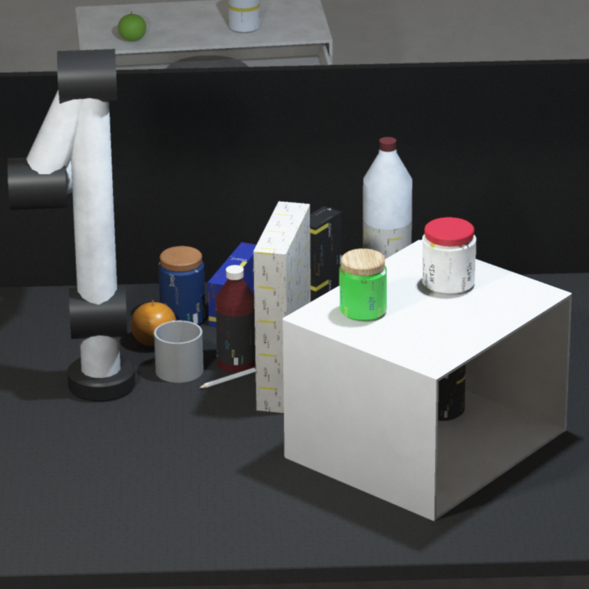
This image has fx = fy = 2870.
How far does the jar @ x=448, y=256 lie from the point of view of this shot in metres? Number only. 4.68
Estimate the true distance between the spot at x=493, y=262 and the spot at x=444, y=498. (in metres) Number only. 1.14
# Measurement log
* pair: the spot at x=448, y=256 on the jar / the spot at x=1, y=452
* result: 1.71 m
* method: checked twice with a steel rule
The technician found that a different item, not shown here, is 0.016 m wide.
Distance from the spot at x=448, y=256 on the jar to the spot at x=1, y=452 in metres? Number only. 1.71
